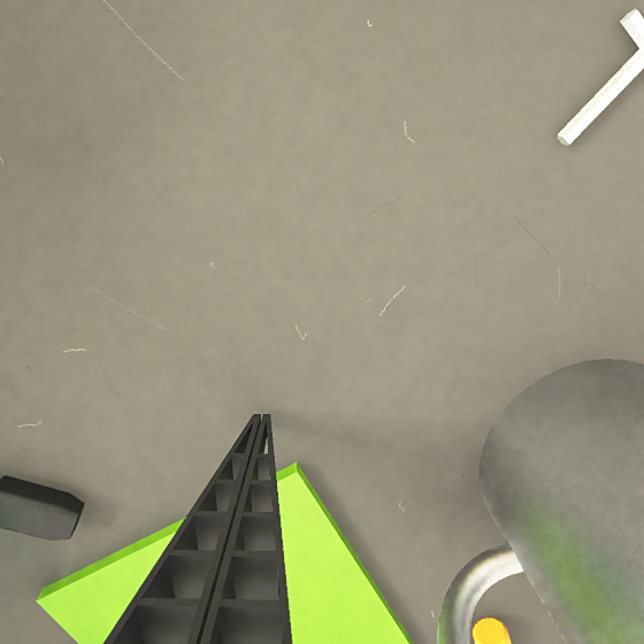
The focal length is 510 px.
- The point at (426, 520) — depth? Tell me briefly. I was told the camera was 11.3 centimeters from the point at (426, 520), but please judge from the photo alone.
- 19.4 centimeters or so.
